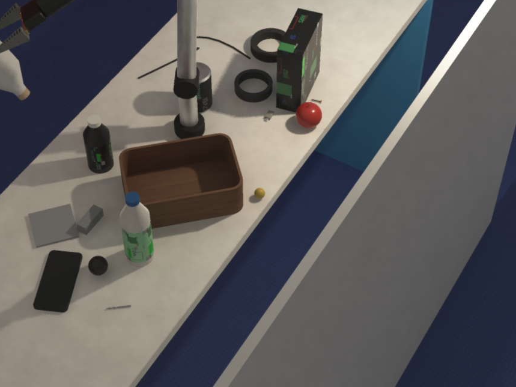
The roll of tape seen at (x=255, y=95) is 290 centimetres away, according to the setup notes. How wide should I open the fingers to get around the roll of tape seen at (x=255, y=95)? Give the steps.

Distance from the camera = 290.0 cm (as stated)
Opposite edges: (234, 85), (272, 85)
Size in the image = 272 - 234 = 38 px
Focal length ≈ 1100 px
Actual size = distance from the camera * size in the image / focal length = 290.0 * 38 / 1100 = 10.0 cm
